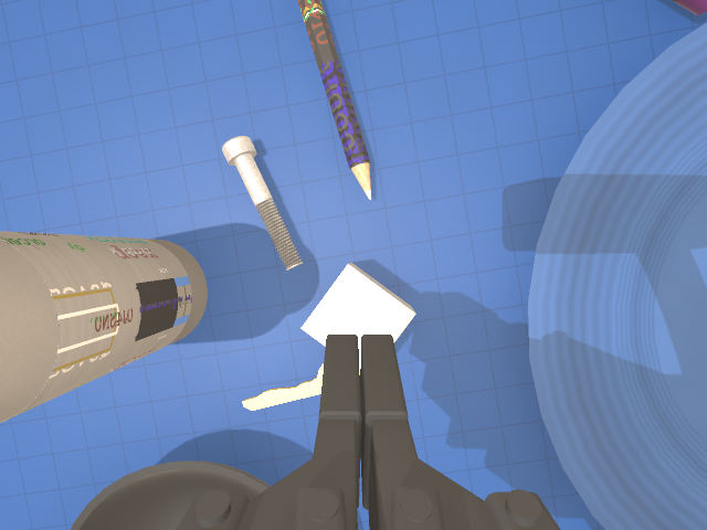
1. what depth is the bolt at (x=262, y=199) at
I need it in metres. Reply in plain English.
It's 0.159 m away.
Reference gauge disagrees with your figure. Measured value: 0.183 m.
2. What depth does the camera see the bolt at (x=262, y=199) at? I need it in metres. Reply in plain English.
That's 0.183 m.
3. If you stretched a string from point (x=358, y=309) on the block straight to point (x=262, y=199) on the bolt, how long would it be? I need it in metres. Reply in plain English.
I get 0.068 m.
